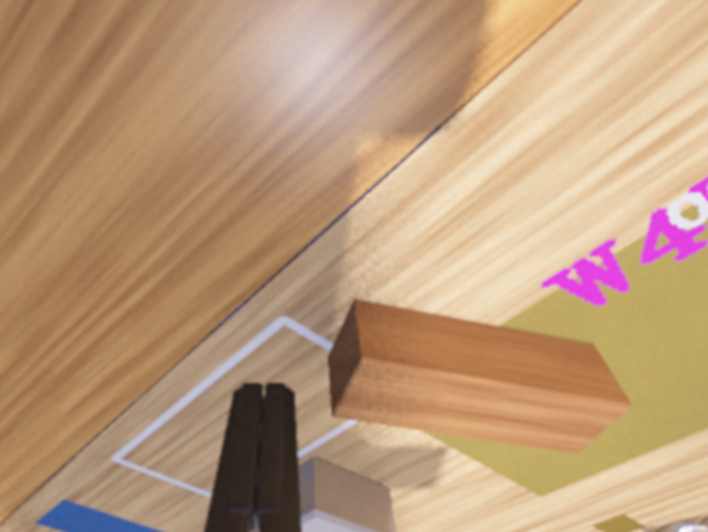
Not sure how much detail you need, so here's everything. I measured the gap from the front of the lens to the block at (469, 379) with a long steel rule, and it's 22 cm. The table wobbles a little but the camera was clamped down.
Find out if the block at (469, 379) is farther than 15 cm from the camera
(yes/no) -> Yes.
